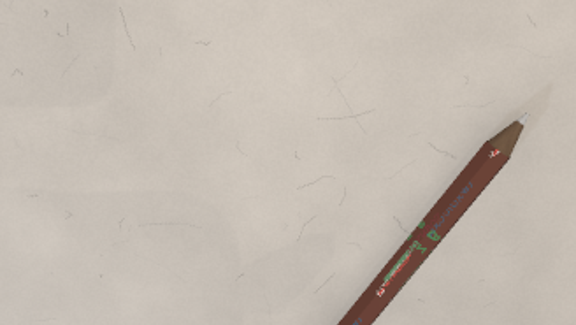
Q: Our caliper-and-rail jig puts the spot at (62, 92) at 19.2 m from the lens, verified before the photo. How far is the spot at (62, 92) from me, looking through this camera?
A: It looks closer to 19.2cm, so I'd double-check that 19.2 m.
